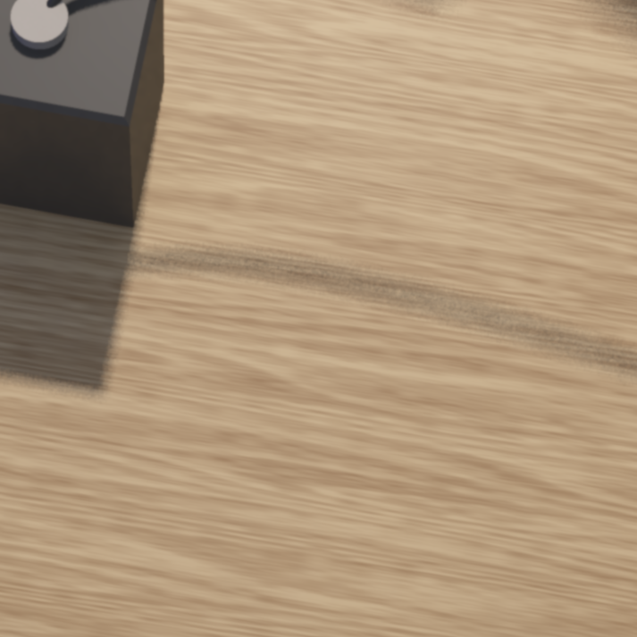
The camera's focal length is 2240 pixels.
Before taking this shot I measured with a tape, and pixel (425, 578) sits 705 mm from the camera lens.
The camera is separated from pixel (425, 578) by 705 mm.
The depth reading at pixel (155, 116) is 738 mm.
